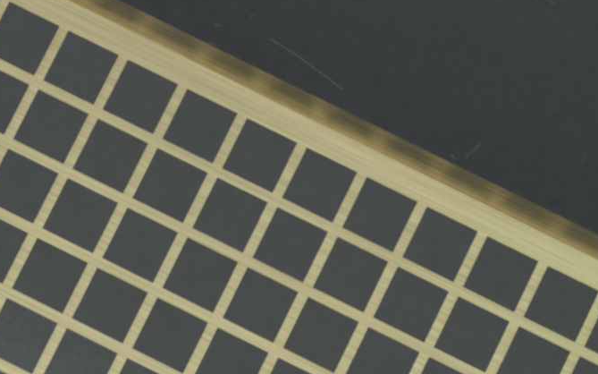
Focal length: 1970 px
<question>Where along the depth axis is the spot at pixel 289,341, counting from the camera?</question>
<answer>55.4 cm</answer>
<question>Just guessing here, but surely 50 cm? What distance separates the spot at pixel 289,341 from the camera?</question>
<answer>55.4 cm</answer>
